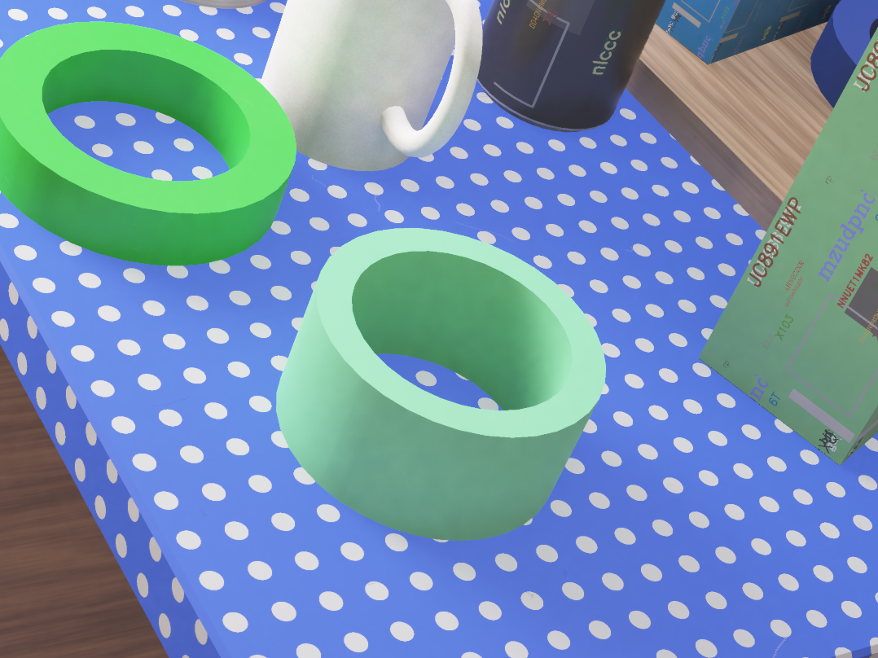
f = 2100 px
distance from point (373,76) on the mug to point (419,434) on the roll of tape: 18.8 centimeters.
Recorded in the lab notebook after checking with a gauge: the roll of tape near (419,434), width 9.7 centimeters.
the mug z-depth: 78.6 centimeters.
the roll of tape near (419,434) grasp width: 9.7 centimeters.
